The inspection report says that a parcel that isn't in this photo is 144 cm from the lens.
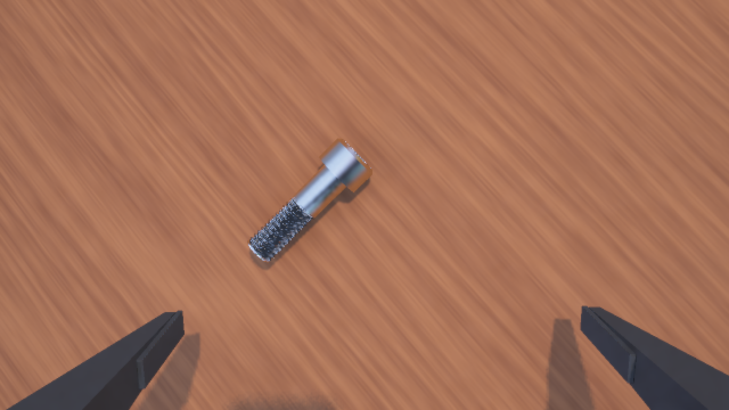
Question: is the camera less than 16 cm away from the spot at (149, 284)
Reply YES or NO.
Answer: NO.

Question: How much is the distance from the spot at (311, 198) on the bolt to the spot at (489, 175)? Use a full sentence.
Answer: Measured in 3D, the distance from the spot at (311, 198) on the bolt to the spot at (489, 175) is 6 cm.

